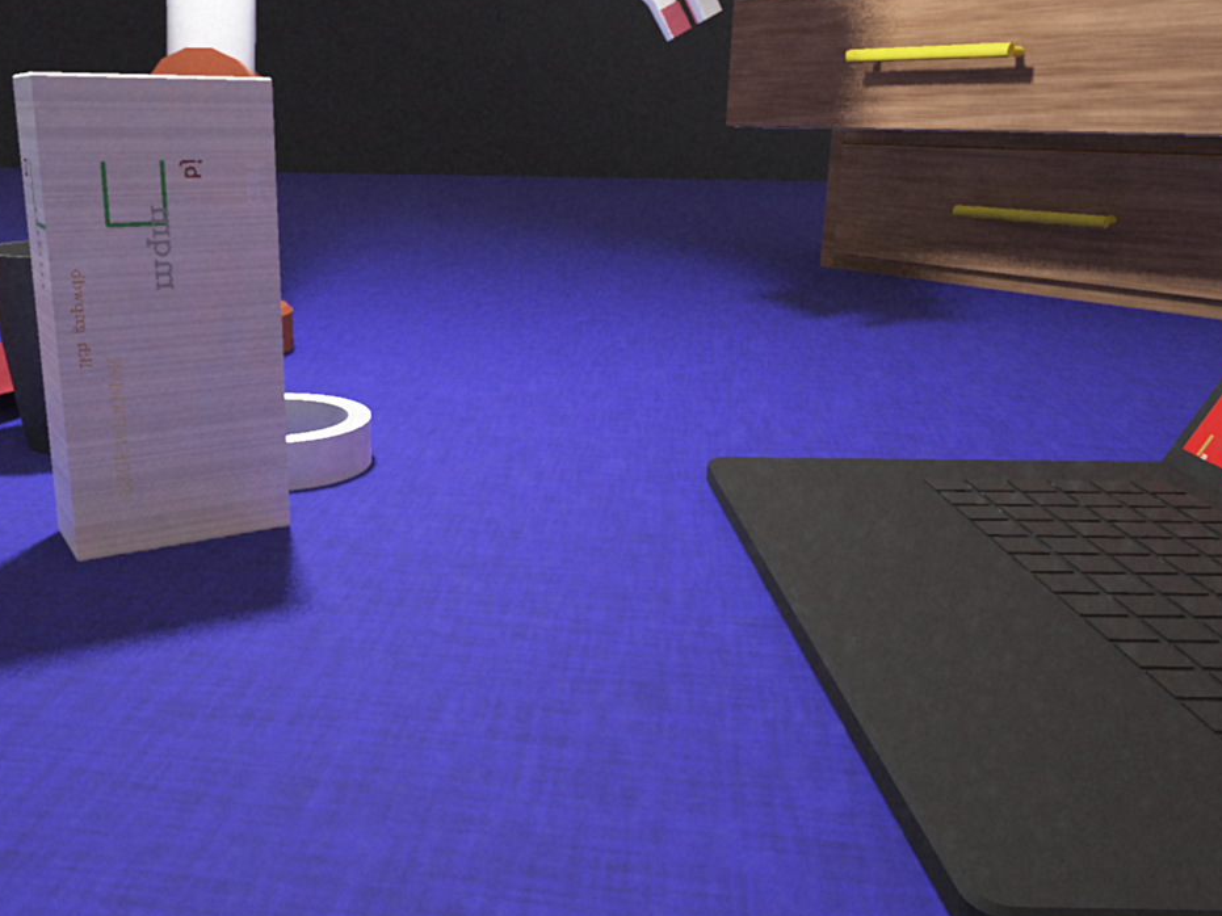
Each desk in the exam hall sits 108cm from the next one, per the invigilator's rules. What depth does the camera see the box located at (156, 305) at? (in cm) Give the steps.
Physical size: about 9.3 cm
Edges: (37, 318), (280, 294)
Size in pixels = sqrt((280 - 37)^2 + (318 - 294)^2) = 244 px
Focal length: about 1150 px
Distance from the camera = focal length * physical size / size in pixels = 1150 * 9.3 / 244 = 43.8 cm
